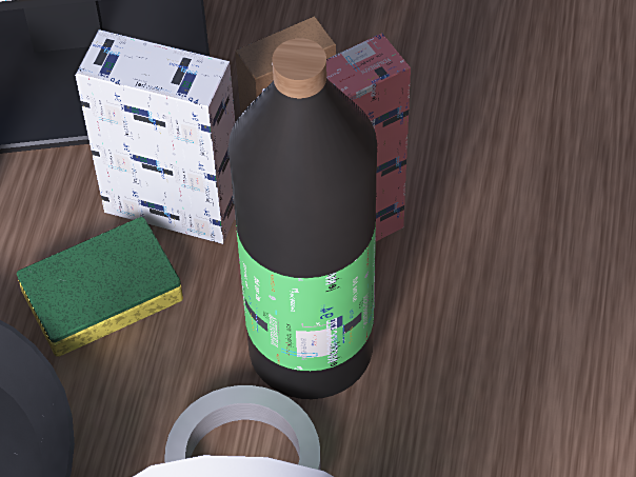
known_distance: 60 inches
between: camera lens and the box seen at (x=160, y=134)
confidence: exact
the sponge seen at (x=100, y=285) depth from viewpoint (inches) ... 62
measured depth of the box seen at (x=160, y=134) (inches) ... 60
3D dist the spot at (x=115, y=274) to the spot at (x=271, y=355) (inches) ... 7
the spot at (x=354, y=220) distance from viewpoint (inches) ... 53
